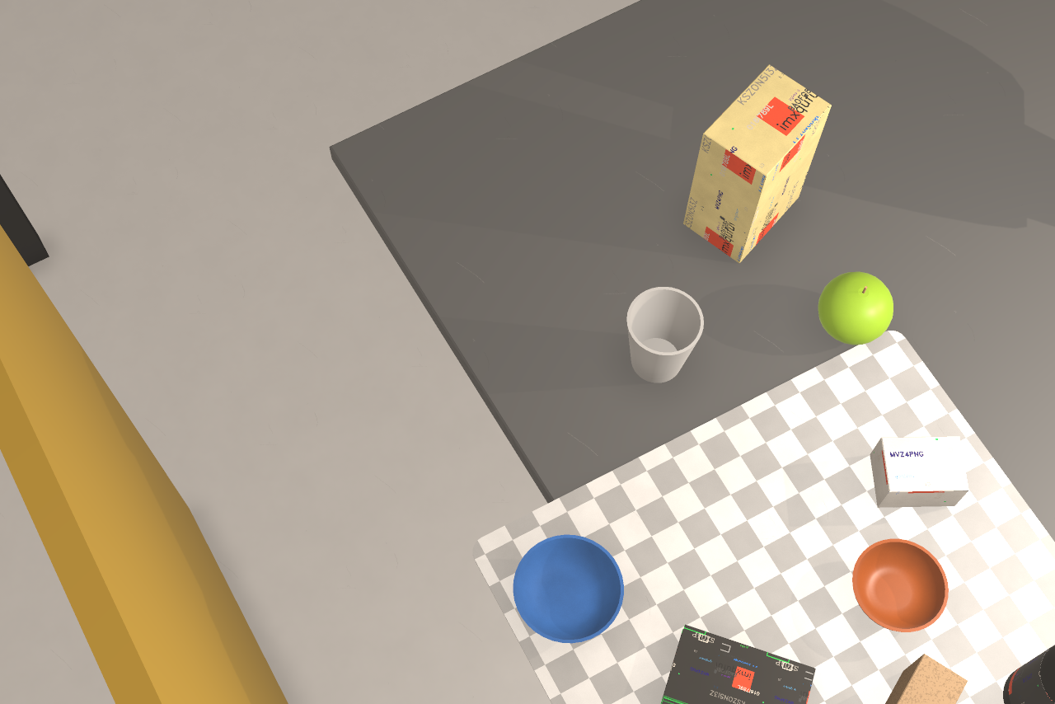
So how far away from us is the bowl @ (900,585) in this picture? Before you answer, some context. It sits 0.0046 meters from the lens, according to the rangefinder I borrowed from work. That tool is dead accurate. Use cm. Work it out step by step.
0.0046 meters can't be right, so I'll go by the picture.
Physical span ≈ 8.2 cm
Edges: (853, 585), (947, 585)
Span in pixels = 947 - 853 = 94 px
Focal length ≈ 1340 px
Distance = focal length · physical span / span in pixels = 1340 · 8.2 / 94 = 116.9 cm
